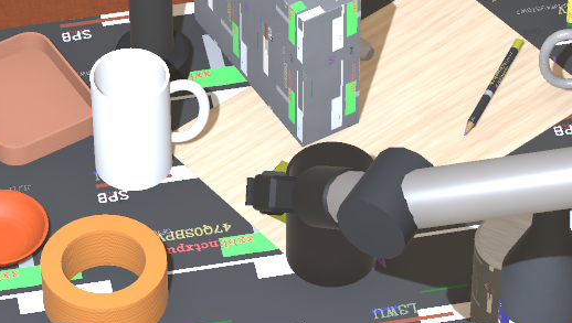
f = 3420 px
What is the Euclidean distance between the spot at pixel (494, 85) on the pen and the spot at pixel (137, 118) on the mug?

37 cm

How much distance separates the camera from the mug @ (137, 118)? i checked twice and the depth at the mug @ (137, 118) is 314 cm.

314 cm

